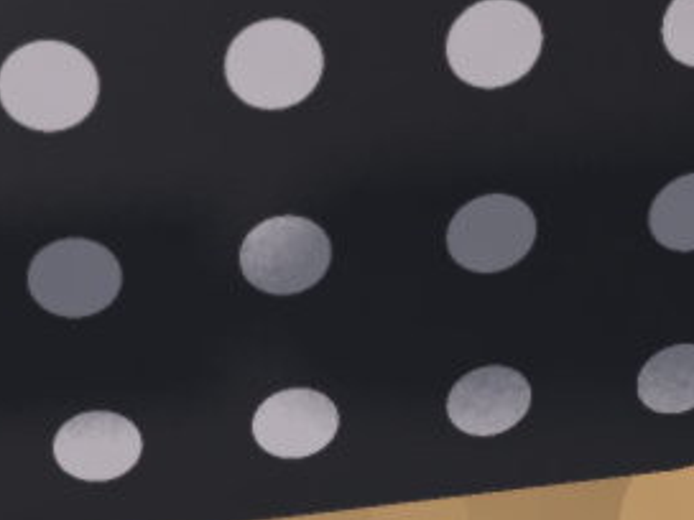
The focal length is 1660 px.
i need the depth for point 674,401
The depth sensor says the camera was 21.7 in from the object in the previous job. 8.6 in.
